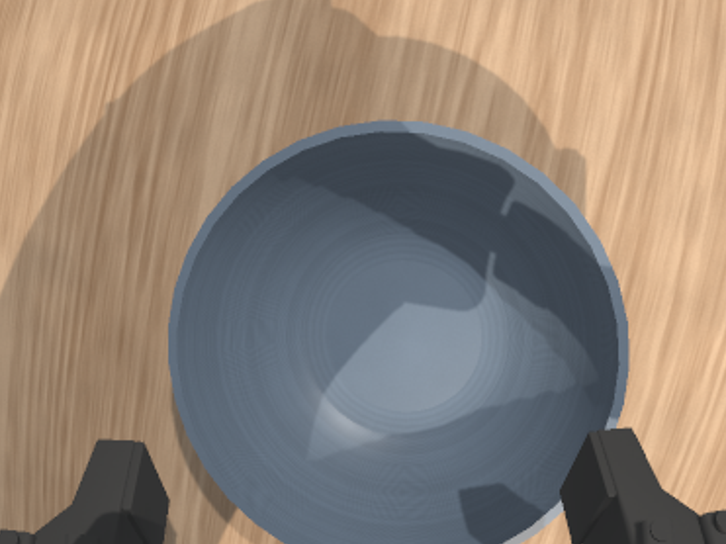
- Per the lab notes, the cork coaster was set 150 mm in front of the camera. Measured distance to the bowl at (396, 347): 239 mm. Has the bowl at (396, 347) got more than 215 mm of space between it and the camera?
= yes
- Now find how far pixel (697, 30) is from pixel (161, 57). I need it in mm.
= 224
